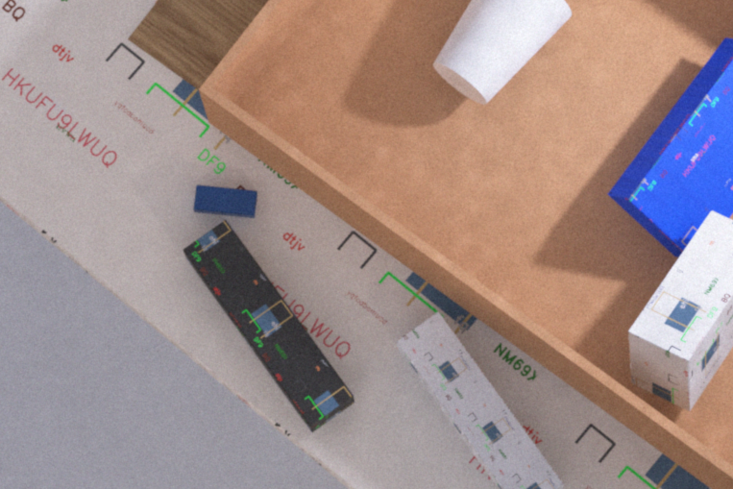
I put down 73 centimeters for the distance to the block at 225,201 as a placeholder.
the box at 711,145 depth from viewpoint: 301 centimeters
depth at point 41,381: 400 centimeters
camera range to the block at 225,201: 307 centimeters
